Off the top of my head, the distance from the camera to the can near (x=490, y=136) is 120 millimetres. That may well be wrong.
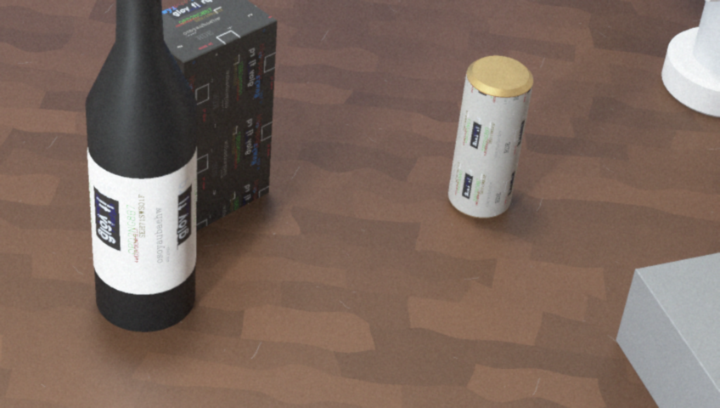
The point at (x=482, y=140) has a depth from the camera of 1189 millimetres.
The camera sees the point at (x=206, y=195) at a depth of 1190 millimetres.
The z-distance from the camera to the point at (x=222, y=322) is 1132 millimetres.
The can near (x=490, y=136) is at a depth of 1184 millimetres.
